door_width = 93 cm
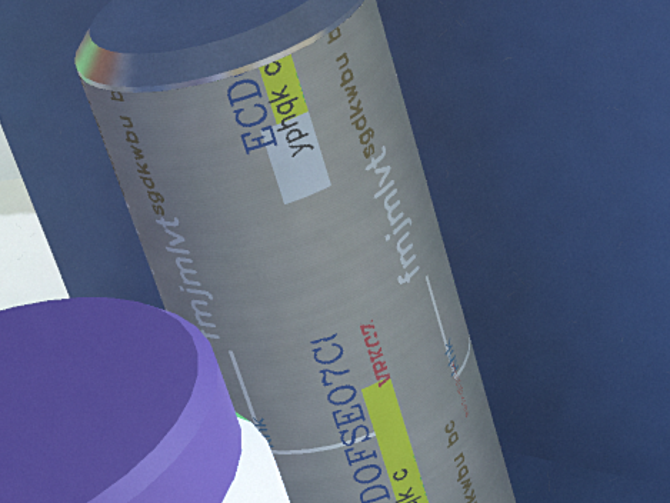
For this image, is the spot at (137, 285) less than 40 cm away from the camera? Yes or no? no
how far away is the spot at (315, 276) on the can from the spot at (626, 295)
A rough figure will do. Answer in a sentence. As the crow flies, the spot at (315, 276) on the can to the spot at (626, 295) is 8 cm.
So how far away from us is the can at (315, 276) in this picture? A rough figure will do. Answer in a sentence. The can at (315, 276) sits 33 cm from the camera.
